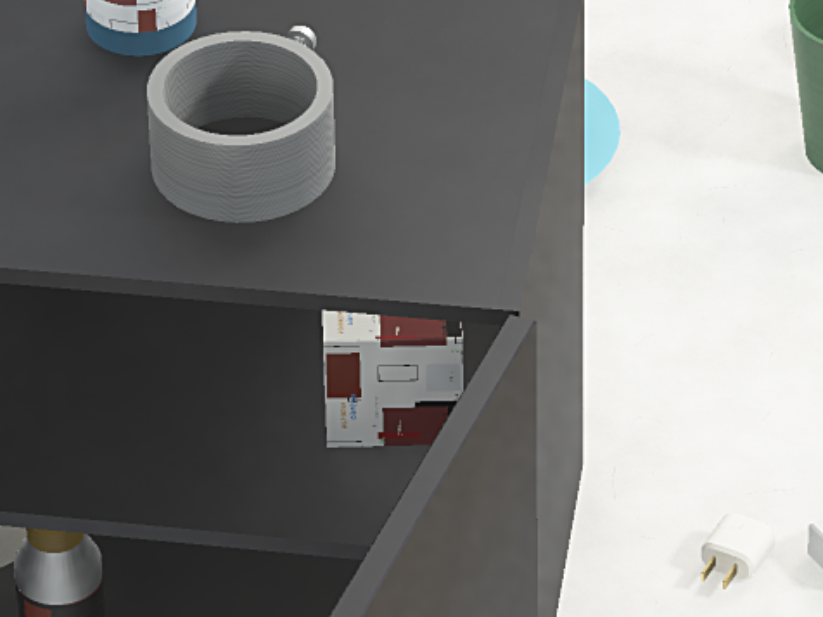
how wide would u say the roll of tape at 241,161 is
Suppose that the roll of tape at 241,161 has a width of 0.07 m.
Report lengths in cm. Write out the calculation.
Actual size = 7.0 cm (as stated)
There's nothing to calculate: the width is 7.0 cm.
